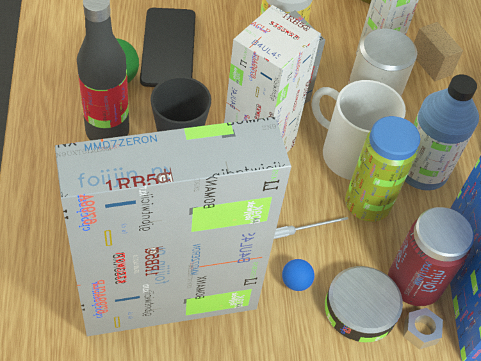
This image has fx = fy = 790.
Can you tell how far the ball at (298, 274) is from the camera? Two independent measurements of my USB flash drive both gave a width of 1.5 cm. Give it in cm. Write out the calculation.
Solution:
True size ≈ 3.7 cm
Edge pixels: (282, 275), (314, 275)
Size in the image = 314 - 282 = 32 px
Distance from the camera = focal length × true size / size in the image = 790 × 3.7 / 32 = 91.3 cm
